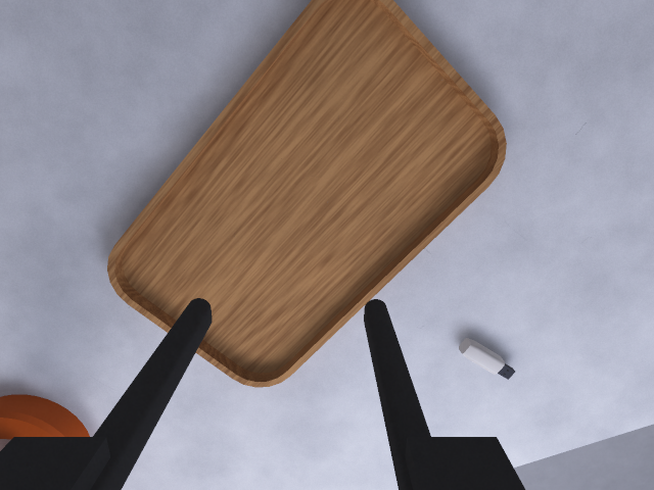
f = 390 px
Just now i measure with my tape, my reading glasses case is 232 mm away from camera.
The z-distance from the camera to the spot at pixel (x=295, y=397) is 291 mm.
